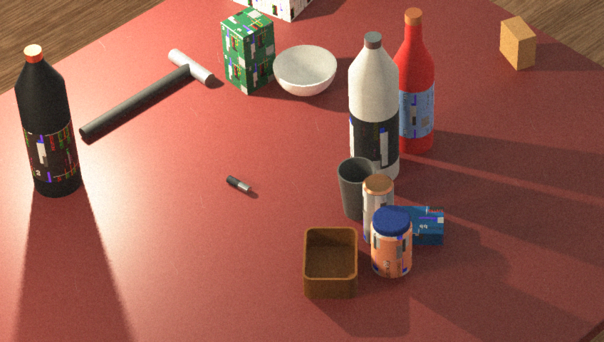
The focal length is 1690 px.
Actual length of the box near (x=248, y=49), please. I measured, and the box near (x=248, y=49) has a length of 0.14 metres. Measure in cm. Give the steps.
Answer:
True span = 14.0 cm, as given
No estimate is needed, so the answer is 14.0 cm.
